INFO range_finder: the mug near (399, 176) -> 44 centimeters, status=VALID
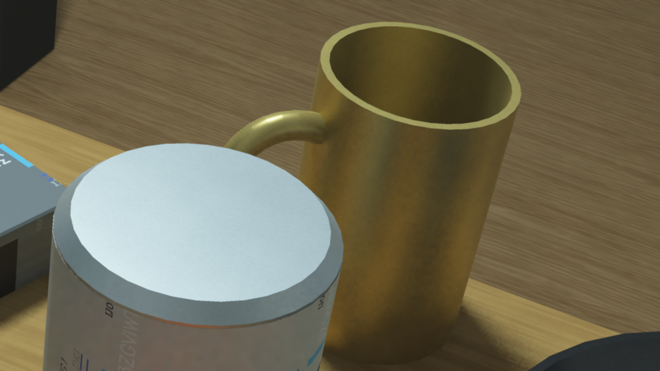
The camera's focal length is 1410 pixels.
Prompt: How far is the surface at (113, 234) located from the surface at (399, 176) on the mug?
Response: 12.4 centimeters.

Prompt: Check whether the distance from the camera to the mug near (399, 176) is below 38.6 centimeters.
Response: No.

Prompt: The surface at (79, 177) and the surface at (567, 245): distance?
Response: 171.9 centimeters.

